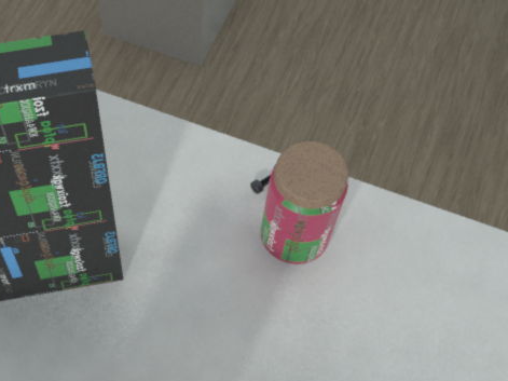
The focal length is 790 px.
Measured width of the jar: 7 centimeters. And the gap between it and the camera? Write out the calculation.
Physical size = 7.0 cm (from the question)
Edges: (266, 195), (339, 210)
Apparent size = sqrt((339 - 266)**2 + (210 - 195)**2) = 75 px
Distance from the camera = focal length * physical size / apparent size = 790 * 7.0 / 75 = 73.7 cm
